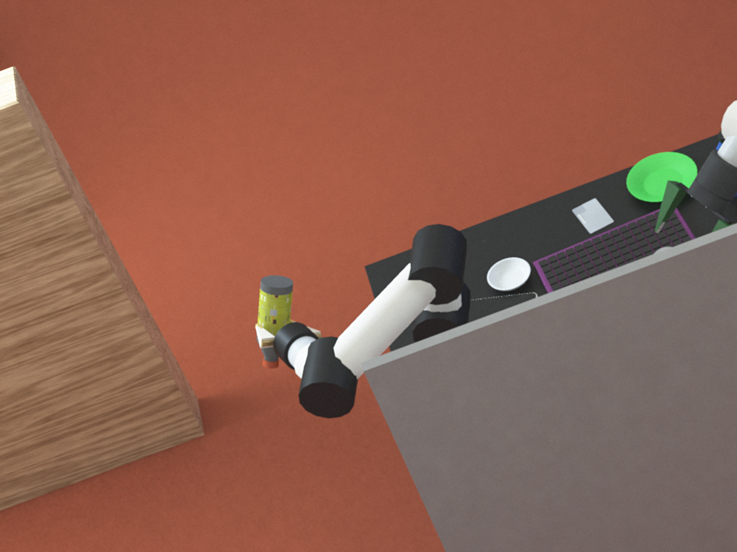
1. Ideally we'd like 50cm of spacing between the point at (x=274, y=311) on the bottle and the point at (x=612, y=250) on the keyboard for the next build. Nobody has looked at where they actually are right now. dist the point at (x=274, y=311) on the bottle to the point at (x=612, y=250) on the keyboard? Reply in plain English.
The point at (x=274, y=311) on the bottle and the point at (x=612, y=250) on the keyboard are 68cm apart.
